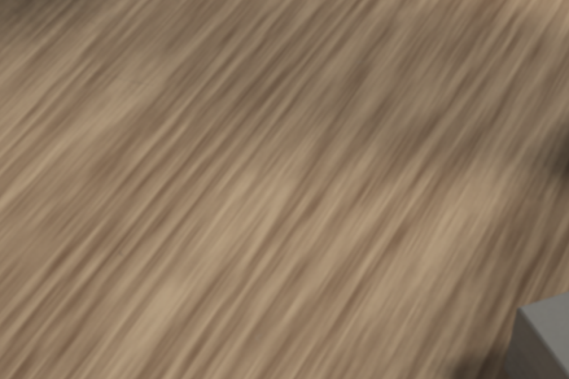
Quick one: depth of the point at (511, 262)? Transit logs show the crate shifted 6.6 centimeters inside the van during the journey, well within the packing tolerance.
Its depth is about 36.6 centimeters.

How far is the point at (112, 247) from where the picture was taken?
36.9 centimeters or so.

